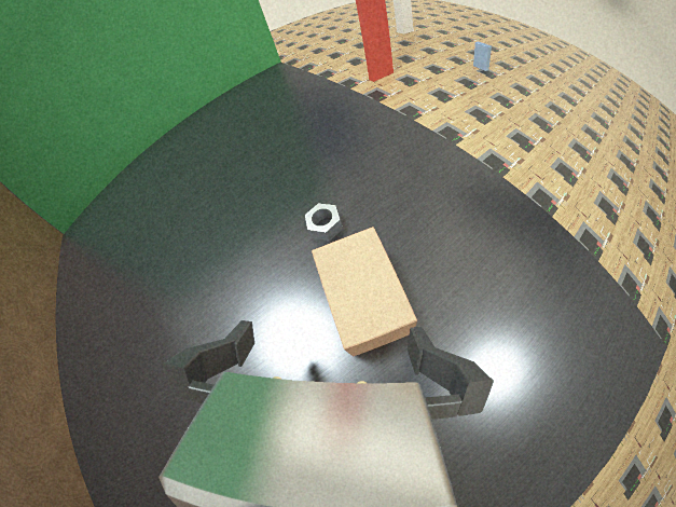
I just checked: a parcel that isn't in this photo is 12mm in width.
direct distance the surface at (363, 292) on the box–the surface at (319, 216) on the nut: 115mm
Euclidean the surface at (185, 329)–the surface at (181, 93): 528mm
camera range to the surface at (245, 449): 62mm
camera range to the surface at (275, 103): 432mm
